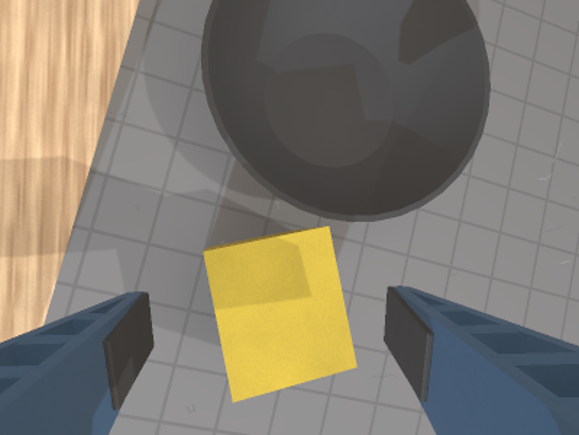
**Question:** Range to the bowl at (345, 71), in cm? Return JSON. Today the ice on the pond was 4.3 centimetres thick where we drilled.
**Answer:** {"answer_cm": 19.8}

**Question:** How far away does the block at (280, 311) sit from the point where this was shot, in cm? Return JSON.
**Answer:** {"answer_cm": 12.4}

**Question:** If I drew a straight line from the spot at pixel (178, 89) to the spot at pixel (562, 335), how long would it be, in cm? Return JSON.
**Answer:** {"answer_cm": 27.8}

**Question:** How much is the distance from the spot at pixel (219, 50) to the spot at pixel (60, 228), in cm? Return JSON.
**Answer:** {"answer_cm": 11.7}

